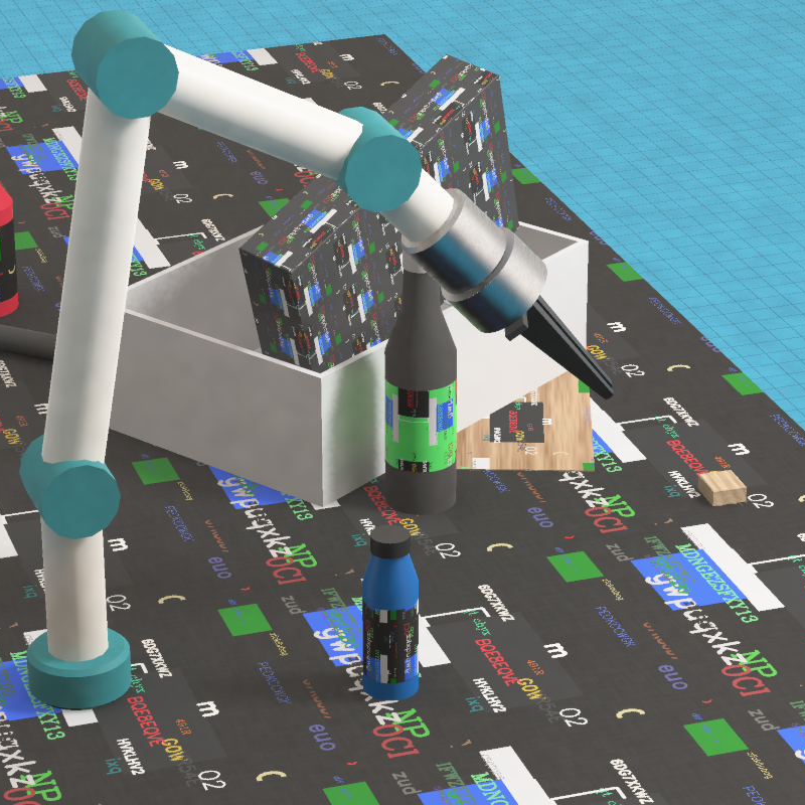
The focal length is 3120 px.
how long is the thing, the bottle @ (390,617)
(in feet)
0.4 ft.
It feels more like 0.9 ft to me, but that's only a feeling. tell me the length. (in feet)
0.4 ft.
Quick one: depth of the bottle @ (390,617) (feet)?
7.6 ft.
